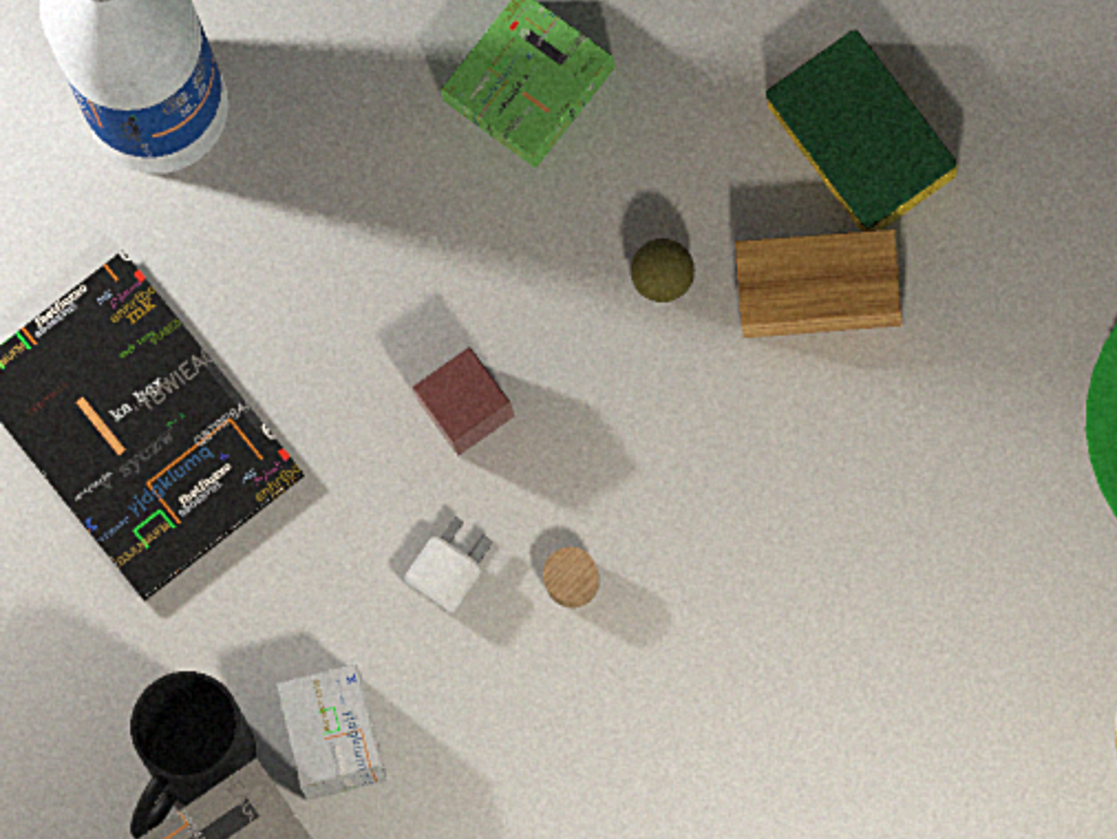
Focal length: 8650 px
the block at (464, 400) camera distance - 5.29 m.
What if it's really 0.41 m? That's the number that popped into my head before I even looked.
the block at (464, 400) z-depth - 5.29 m.
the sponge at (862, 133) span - 0.11 m.
